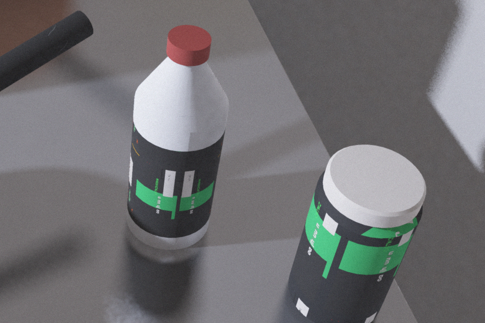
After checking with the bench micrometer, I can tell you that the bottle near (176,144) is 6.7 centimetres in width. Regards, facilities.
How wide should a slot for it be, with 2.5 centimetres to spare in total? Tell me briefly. It works out to 9.2 centimetres.
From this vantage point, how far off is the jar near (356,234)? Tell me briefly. It's 53.3 centimetres away.
